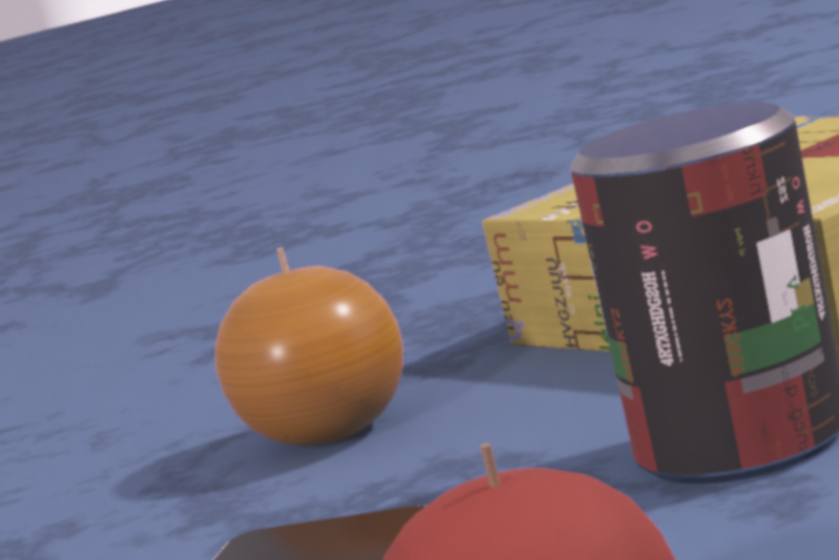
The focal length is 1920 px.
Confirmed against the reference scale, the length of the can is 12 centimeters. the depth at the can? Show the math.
Real span = 12.0 cm (given)
Edge pixels: (677, 115), (749, 477)
Span in pixels = sqrt((749 - 677)^2 + (477 - 115)^2) = 369 px
Distance = focal length * real span / span in pixels = 1920 * 12.0 / 369 = 62.4 cm
